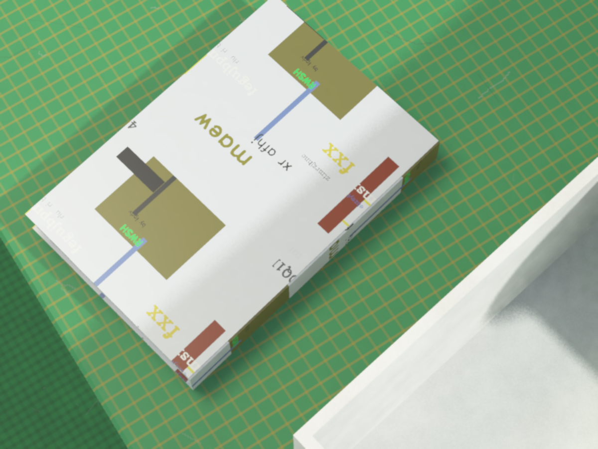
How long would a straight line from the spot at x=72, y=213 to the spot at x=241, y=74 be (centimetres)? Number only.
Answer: 11.5
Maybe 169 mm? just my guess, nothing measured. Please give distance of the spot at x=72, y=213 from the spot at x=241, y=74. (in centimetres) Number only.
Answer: 11.5
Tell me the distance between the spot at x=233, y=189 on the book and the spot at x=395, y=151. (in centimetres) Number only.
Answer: 8.6
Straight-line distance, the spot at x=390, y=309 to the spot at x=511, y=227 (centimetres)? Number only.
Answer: 7.8
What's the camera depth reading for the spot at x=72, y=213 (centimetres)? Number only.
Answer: 73.7
